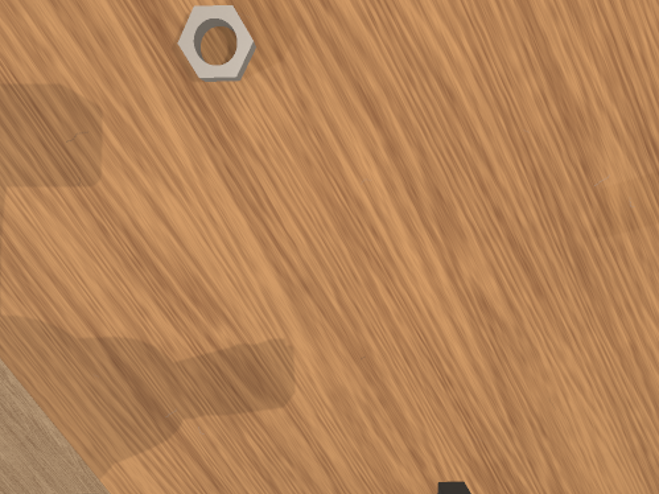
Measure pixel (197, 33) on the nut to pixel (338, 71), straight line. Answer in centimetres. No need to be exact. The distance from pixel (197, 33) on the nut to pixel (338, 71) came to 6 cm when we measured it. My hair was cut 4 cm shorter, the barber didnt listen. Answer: 6 cm
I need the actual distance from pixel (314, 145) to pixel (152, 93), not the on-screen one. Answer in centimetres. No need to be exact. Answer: about 7 cm
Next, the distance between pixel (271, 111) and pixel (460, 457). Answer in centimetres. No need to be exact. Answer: about 20 cm
